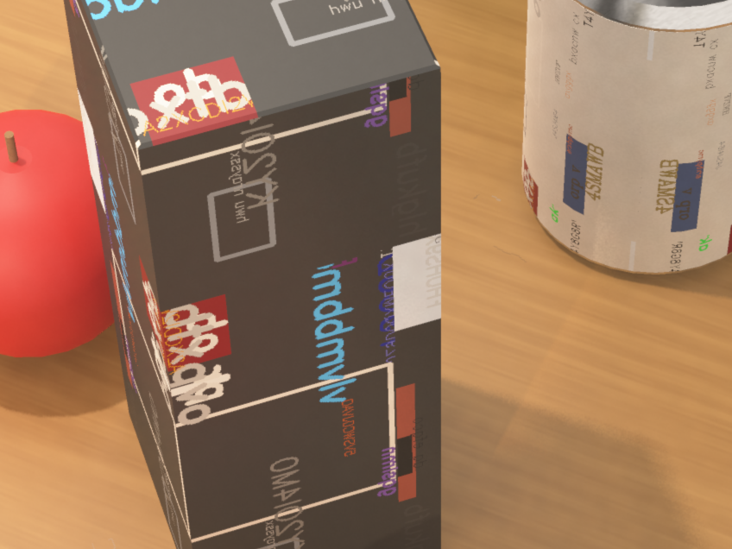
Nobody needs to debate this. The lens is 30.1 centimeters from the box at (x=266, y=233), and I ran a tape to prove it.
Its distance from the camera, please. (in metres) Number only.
0.301

